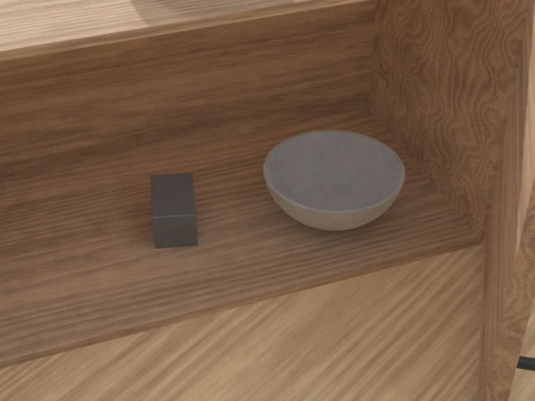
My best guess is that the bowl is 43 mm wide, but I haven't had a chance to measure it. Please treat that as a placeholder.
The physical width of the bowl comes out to 108 mm.
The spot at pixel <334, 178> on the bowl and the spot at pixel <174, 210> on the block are 150 mm apart.
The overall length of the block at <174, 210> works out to 62 mm.
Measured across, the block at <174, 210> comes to 33 mm.
